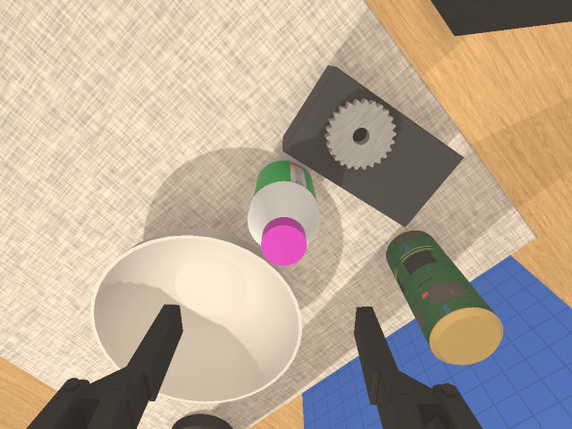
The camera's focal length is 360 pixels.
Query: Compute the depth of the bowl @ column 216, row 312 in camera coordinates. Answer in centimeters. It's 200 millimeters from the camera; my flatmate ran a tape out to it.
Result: 20 cm.
